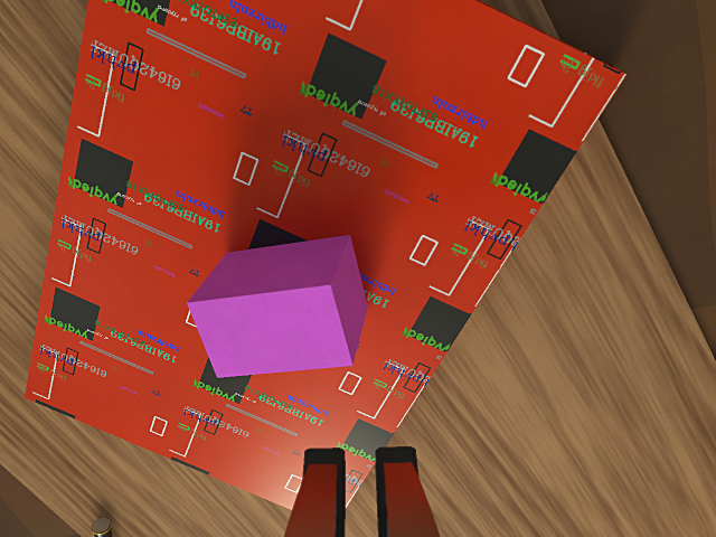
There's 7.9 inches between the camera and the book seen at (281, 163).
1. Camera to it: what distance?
7.9 inches
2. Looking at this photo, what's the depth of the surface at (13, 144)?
8.9 inches
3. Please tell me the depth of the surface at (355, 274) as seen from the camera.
8.2 inches
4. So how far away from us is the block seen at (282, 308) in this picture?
7.2 inches
